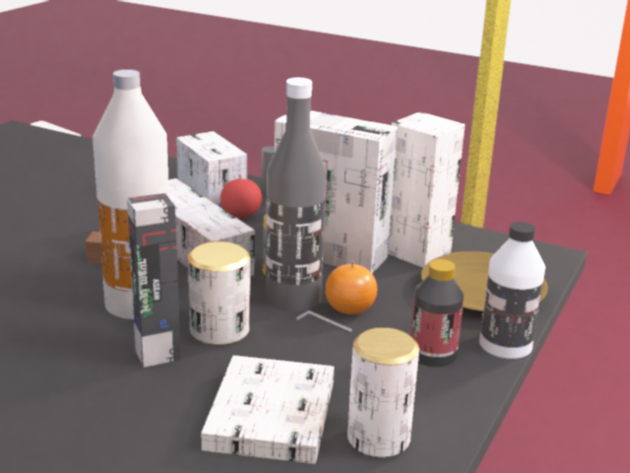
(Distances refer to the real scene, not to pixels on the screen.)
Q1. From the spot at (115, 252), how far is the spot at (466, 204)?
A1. Approx. 228.2 centimetres

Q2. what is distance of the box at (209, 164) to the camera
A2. Approx. 148.2 centimetres

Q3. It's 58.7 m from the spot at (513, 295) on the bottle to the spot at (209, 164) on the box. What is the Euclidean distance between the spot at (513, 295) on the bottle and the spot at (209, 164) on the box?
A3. 58.7 m can't be right. It looks like about 58.7 centimetres.

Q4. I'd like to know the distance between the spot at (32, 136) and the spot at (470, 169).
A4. Approx. 181.1 centimetres

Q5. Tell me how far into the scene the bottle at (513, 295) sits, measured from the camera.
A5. Approx. 110.1 centimetres

